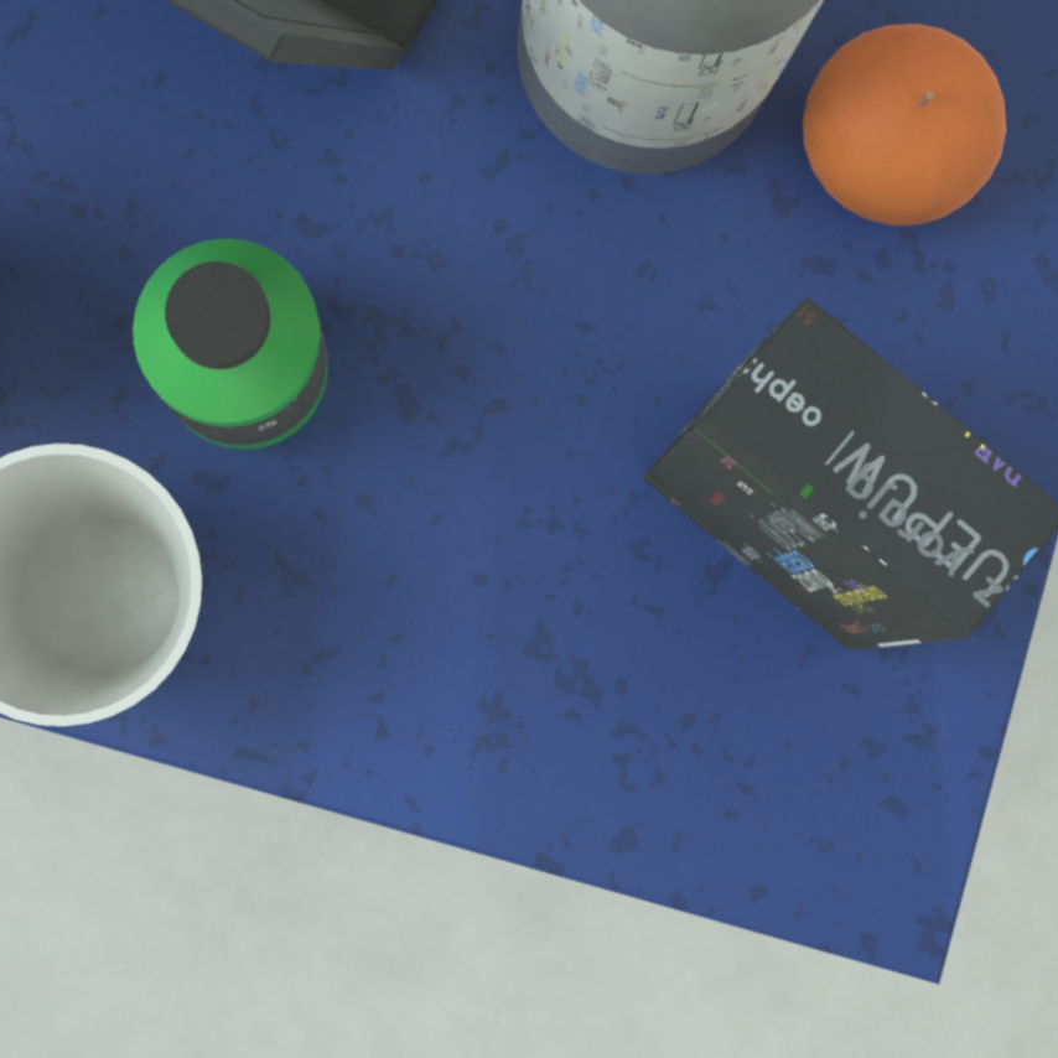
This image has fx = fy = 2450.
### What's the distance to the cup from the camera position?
It's about 81.7 cm away.

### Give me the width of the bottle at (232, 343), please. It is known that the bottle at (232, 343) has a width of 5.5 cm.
5.5 cm wide.

